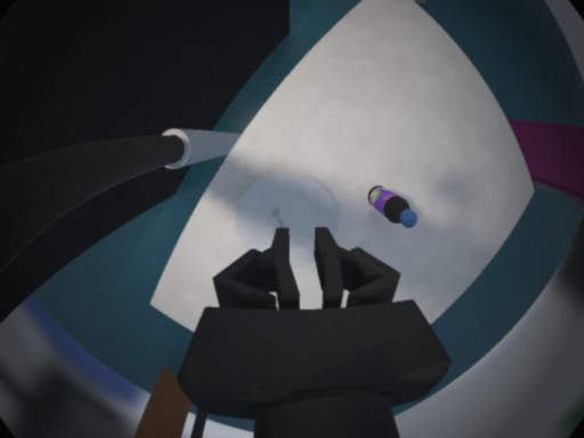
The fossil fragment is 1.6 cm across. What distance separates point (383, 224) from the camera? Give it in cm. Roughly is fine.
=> 50 cm
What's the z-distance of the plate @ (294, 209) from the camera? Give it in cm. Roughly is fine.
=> 48 cm
